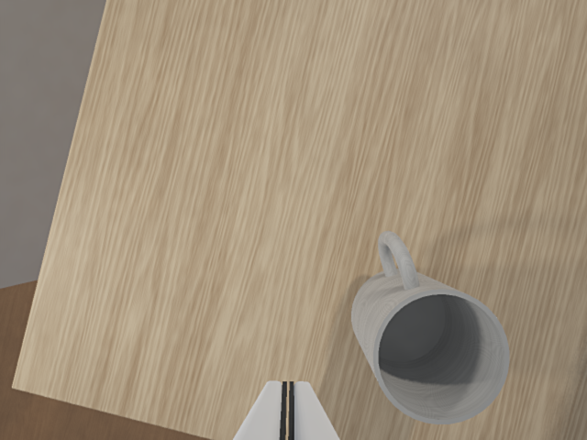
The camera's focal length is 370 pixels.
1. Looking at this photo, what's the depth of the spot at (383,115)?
0.314 meters
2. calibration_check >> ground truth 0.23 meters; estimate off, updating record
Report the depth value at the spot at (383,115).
0.23 meters
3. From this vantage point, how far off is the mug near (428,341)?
0.227 meters
